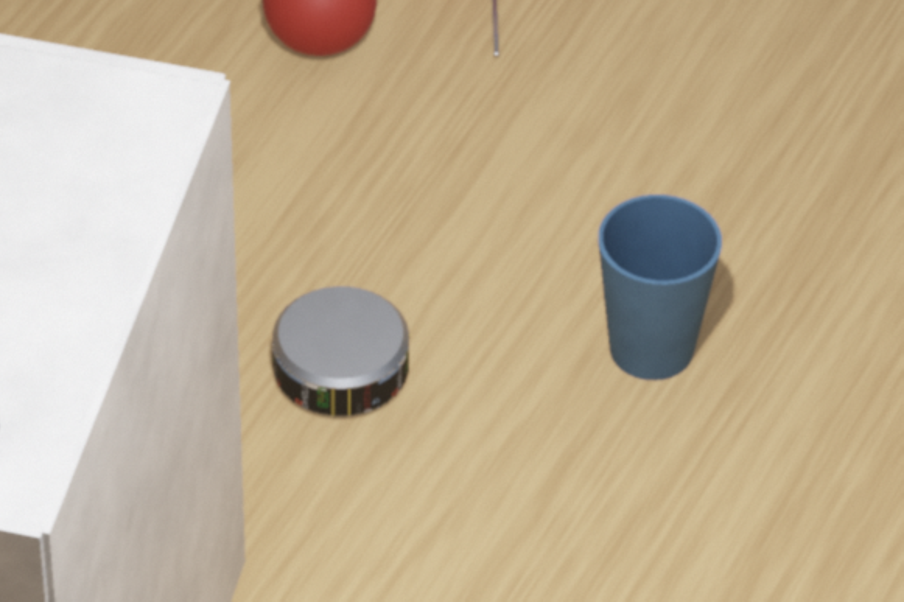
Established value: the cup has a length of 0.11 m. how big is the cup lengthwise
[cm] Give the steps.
Real size ≈ 11.0 cm (given)
Answer: 11.0 cm
